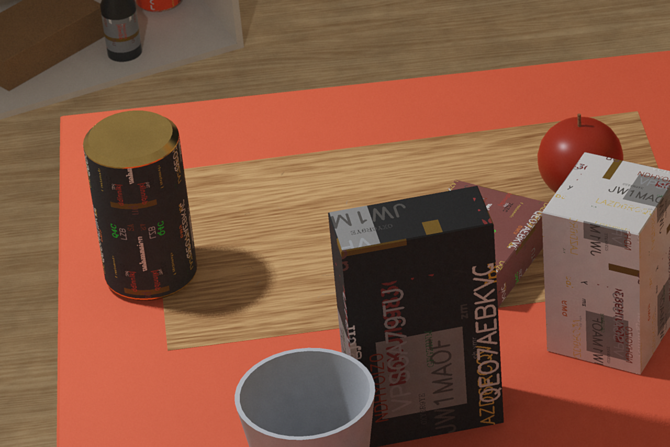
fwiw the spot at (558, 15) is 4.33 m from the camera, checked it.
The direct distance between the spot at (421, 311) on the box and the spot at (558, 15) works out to 2.39 m.
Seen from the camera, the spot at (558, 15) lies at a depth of 4.33 m.
